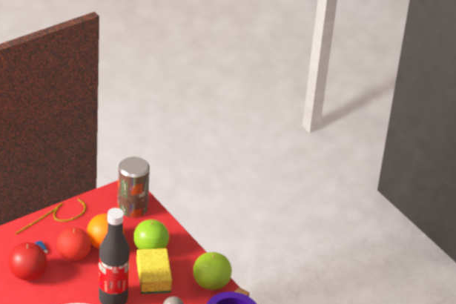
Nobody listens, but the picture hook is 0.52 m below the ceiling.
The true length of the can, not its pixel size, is 0.13 m.
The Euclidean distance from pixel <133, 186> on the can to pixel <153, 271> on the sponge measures 0.21 m.
